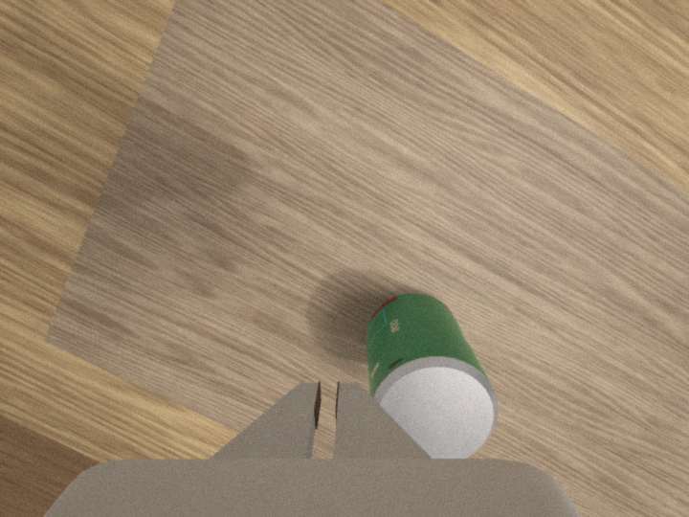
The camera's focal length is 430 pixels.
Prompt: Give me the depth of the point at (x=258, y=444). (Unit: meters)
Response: 0.112 m

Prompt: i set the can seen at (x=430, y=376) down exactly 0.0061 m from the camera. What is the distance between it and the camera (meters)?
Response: It looks closer to 0.239 m, so I'd double-check that 0.0061 m.

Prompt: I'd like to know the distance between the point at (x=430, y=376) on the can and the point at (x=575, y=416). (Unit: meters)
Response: 0.212 m

